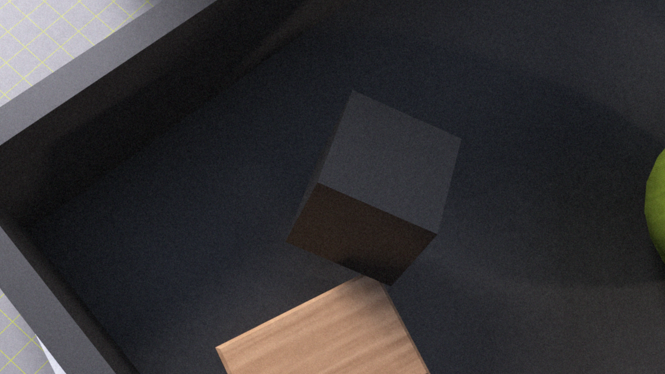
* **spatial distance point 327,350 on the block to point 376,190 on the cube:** 57 millimetres
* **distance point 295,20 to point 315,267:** 98 millimetres
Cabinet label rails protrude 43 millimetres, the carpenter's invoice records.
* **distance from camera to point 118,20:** 312 millimetres
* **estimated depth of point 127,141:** 278 millimetres
